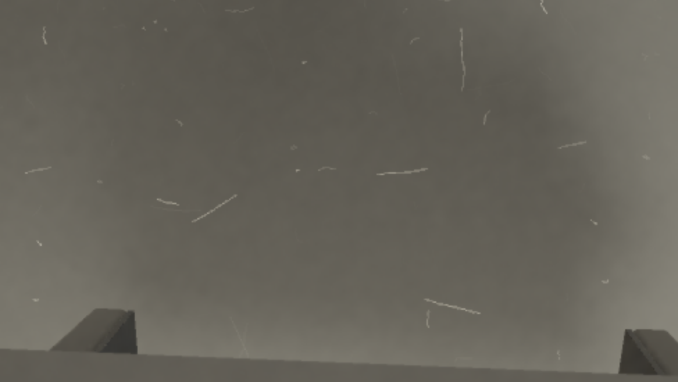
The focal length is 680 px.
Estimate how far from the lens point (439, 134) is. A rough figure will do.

around 17 cm

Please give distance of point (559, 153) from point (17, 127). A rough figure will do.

around 14 cm

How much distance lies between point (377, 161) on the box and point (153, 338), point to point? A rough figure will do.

around 7 cm

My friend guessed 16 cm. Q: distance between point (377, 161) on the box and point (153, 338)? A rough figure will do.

around 7 cm

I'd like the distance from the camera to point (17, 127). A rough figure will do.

around 18 cm

